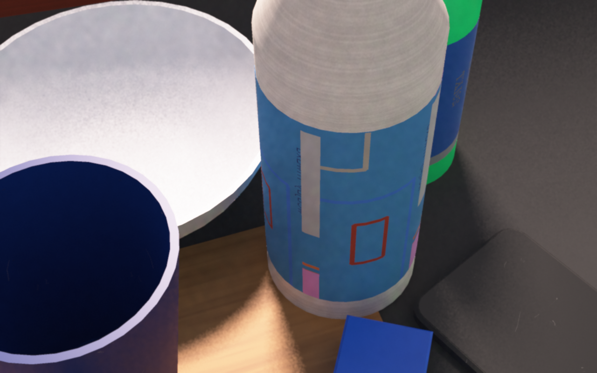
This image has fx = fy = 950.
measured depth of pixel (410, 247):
41cm
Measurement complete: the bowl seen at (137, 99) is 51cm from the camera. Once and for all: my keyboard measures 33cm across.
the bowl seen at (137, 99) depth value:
51cm
